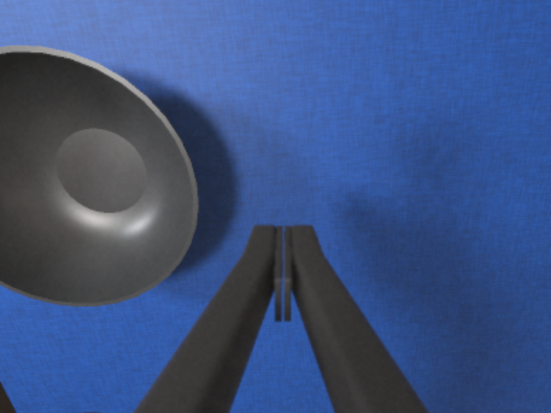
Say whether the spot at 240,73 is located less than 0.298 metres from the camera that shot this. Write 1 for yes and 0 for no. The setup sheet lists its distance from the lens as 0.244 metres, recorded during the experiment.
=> 1
